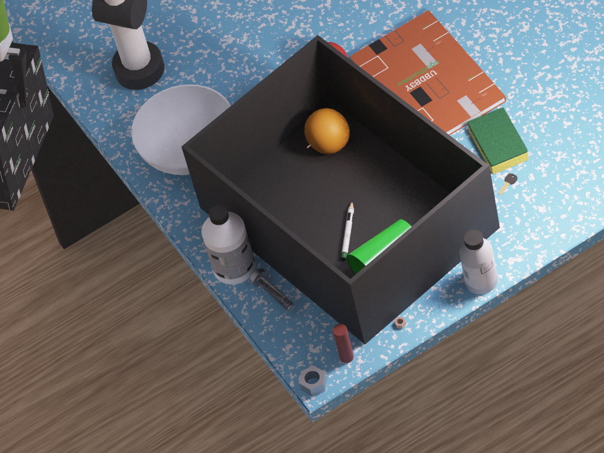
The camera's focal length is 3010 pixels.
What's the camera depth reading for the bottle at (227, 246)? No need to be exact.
4.8 meters
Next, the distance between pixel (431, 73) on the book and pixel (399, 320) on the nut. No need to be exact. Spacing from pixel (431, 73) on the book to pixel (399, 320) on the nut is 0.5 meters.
0.5 meters
